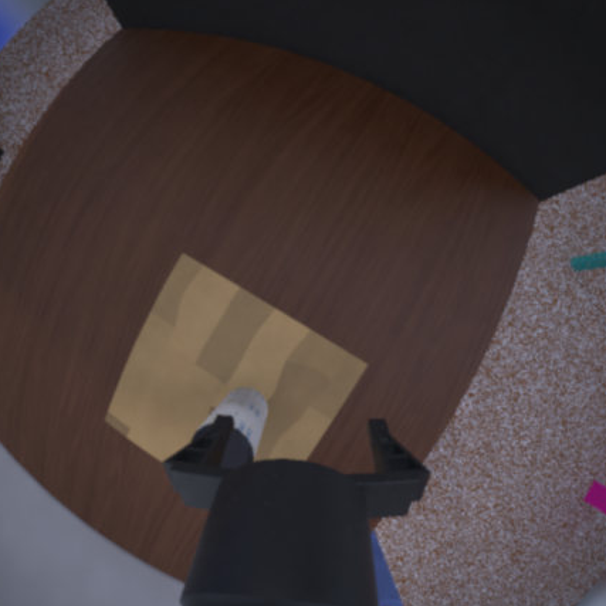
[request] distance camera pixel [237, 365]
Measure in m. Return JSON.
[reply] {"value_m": 0.337}
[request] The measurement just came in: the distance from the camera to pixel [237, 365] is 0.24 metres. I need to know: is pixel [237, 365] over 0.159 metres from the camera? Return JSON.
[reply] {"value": true}
